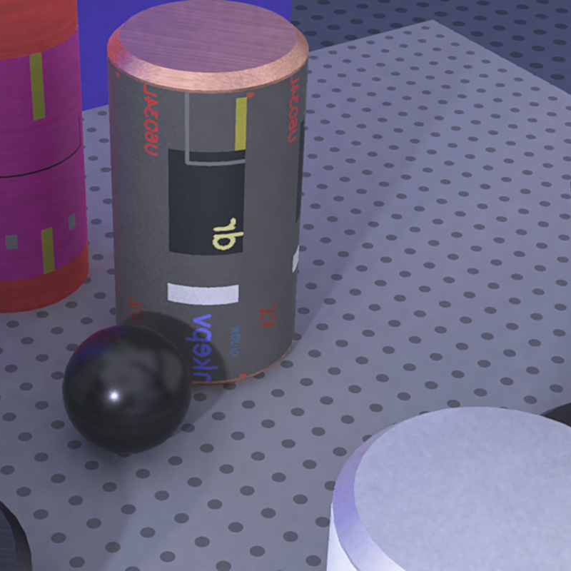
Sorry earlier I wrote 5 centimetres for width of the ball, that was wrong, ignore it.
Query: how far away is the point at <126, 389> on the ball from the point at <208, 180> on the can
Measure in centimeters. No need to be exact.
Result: 7 centimetres
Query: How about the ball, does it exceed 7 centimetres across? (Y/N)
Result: N
